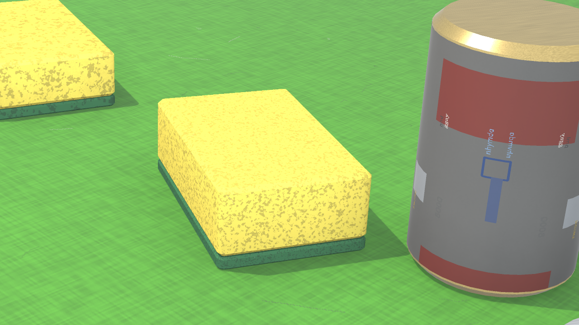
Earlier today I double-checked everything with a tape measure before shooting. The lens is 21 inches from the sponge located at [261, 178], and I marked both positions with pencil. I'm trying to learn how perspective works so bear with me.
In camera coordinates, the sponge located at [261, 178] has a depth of 21 inches.
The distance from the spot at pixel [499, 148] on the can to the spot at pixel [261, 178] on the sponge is 5 inches.
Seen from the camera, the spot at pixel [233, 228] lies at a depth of 21 inches.
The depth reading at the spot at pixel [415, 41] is 35 inches.
